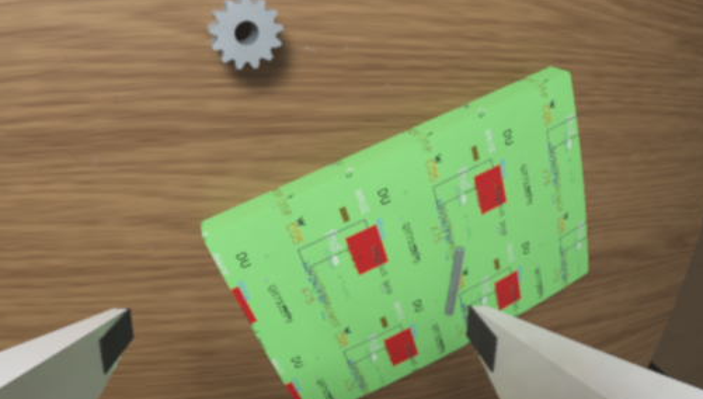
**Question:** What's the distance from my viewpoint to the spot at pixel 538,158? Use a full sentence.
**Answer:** The camera sees the spot at pixel 538,158 at a depth of 28.3 cm.

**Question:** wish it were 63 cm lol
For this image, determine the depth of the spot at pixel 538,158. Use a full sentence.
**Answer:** The z-distance from the camera to the spot at pixel 538,158 is 28.3 cm.

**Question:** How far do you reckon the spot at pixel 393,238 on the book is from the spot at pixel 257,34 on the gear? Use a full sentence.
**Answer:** Going straight from the spot at pixel 393,238 on the book to the spot at pixel 257,34 on the gear covers 12.6 cm.

